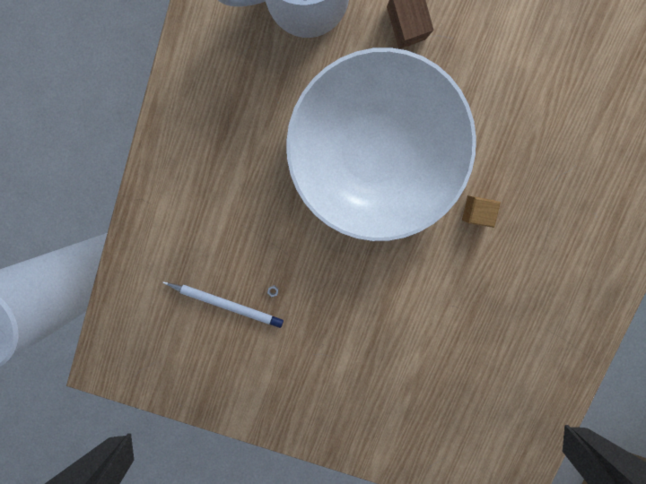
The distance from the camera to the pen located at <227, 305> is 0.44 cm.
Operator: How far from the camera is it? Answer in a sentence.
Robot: I think there's been a mix-up: it looks like 0.444 m, not 0.44 cm.
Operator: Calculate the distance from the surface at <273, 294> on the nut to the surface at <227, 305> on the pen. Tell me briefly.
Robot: Estimated: 0.045 m.
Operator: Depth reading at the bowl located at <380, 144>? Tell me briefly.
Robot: Maybe 0.421 m.
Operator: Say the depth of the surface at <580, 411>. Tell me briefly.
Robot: About 0.473 m from the camera.
